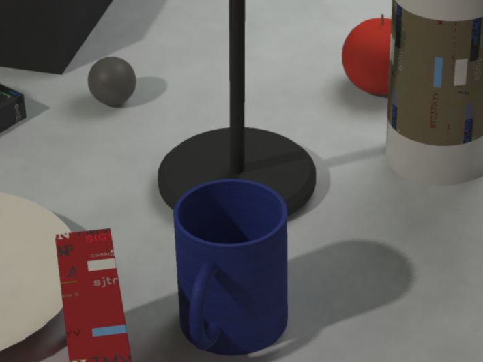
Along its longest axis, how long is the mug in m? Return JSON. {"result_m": 0.126}
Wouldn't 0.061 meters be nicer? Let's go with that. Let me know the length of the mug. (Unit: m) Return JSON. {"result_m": 0.126}
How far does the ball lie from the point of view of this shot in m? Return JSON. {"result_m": 1.343}
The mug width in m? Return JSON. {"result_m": 0.077}
